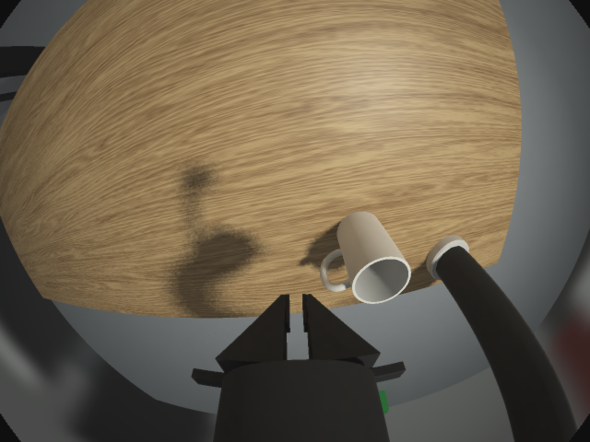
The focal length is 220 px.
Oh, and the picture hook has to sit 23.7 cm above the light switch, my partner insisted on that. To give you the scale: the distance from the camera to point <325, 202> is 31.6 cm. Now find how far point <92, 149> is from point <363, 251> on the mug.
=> I get 48.9 cm.
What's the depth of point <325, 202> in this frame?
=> The camera is 31.6 cm from point <325, 202>.
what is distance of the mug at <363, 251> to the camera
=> The depth is 23.8 cm.
